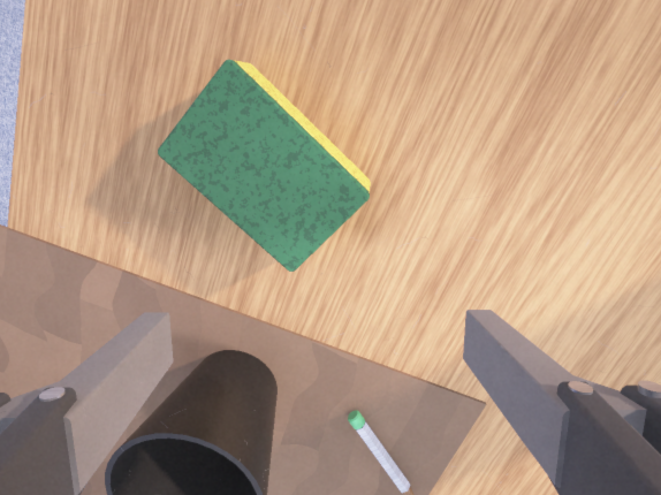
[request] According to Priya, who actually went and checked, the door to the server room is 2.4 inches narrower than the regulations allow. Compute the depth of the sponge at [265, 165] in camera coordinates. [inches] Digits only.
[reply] 7.9
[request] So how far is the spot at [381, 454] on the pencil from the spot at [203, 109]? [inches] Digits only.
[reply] 9.6
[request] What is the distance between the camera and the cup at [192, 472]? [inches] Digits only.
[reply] 10.2
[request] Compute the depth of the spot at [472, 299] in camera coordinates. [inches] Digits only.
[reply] 10
